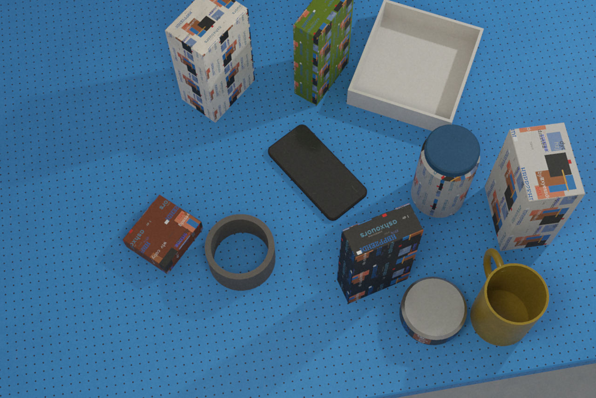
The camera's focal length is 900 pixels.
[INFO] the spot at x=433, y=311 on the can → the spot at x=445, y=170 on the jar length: 18.4 cm
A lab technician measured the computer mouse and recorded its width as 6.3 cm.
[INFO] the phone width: 7.1 cm
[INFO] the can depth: 115.8 cm
